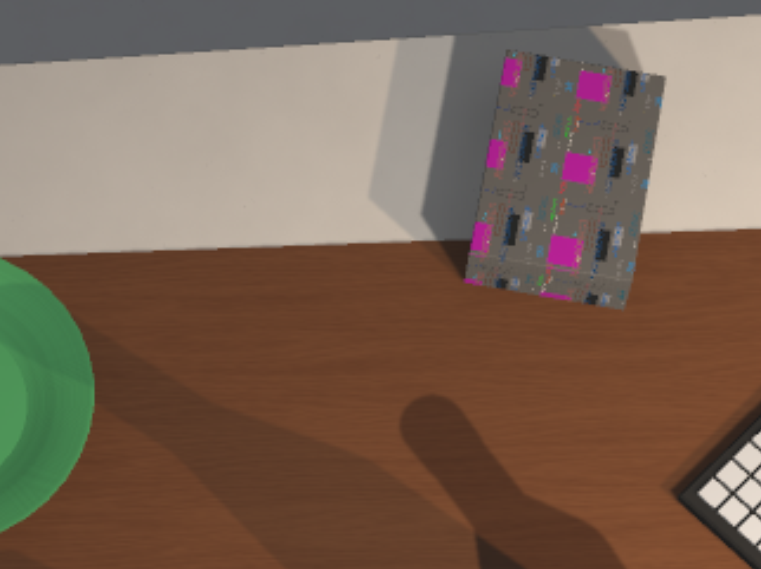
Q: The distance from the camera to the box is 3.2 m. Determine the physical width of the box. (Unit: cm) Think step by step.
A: Depth = 320.0 cm (from the question)
Edge pixels: (486, 166), (647, 193)
Apparent span = √((647 − 486)² + (193 − 166)²) = 163 px
Focal length ≈ 3540 px
Actual span = depth × apparent span / focal length = 320.0 × 163 / 3540 = 14.7 cm
